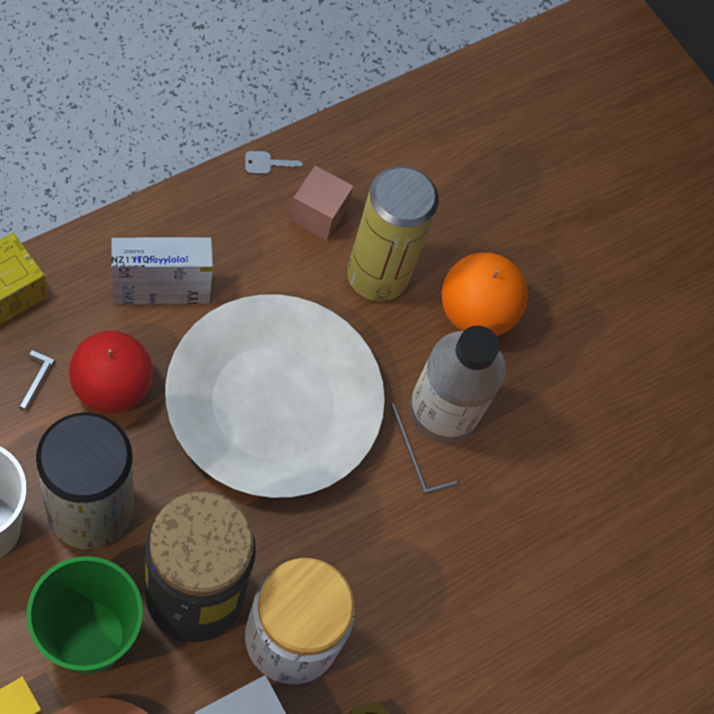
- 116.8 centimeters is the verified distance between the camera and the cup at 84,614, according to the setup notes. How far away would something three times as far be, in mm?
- 3504 mm
